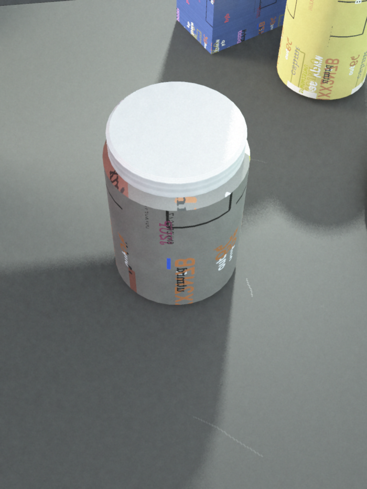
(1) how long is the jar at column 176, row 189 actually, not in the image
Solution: 14 cm.
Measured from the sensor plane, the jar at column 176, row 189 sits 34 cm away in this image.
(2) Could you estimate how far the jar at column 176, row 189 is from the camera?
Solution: 34 cm.
